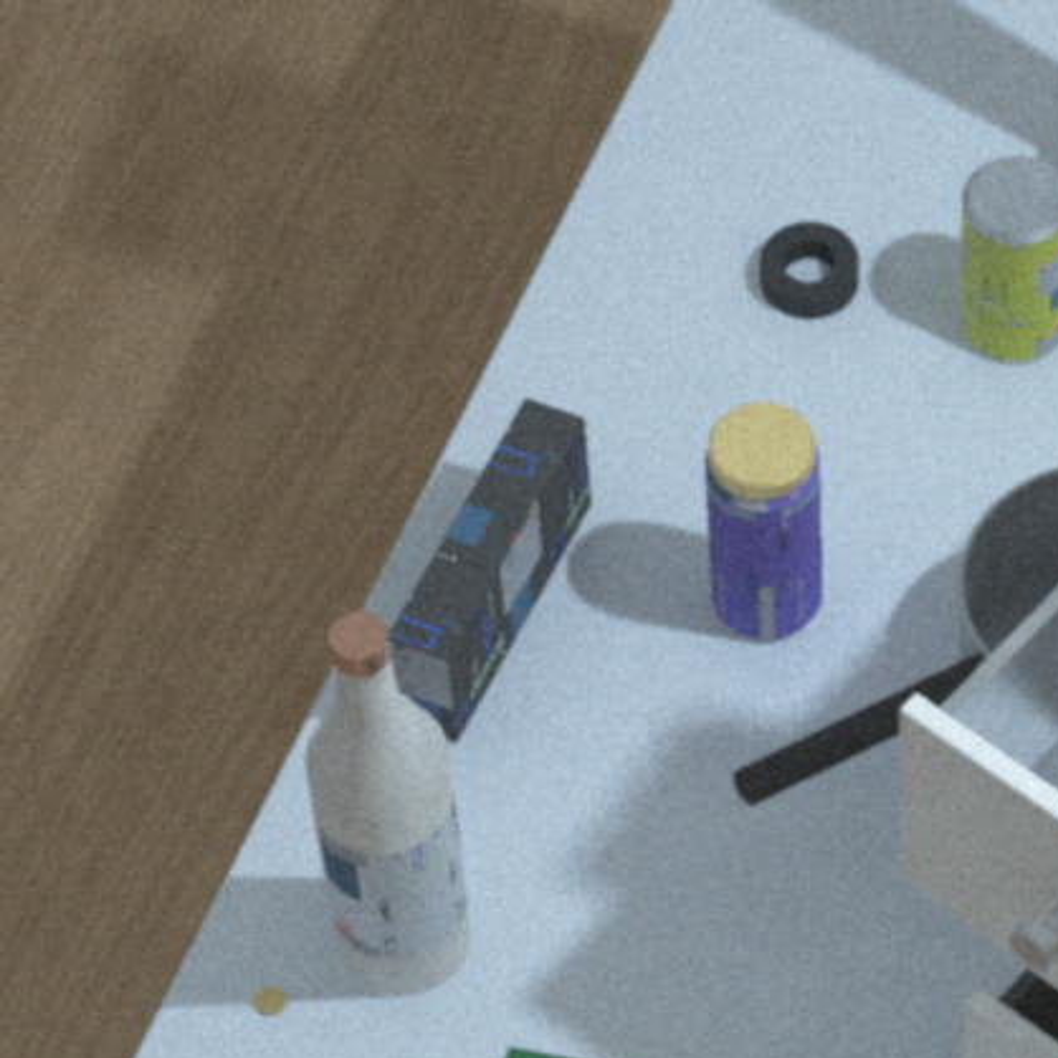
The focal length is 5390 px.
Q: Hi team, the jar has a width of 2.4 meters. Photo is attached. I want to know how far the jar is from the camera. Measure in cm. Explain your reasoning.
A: 2.4 meters can't be right, so I'll go by the picture.
Actual size ~ 6.3 cm
Edges: (709, 523), (821, 518)
Size in pixels = sqrt((821 - 709)**2 + (523 - 518)**2) = 112 px
Depth = focal length * actual size / size in pixels = 5390 * 6.3 / 112 = 303.2 cm
